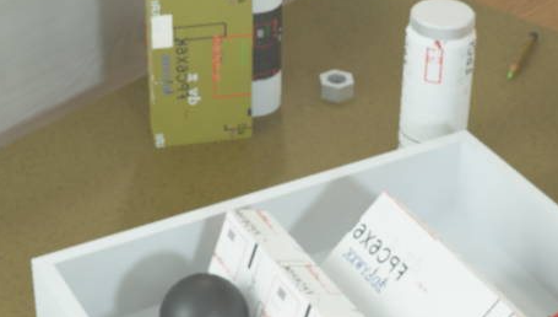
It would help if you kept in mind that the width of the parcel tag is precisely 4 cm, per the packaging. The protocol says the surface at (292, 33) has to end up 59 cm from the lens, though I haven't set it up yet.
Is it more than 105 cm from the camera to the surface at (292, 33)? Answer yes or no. Yes.
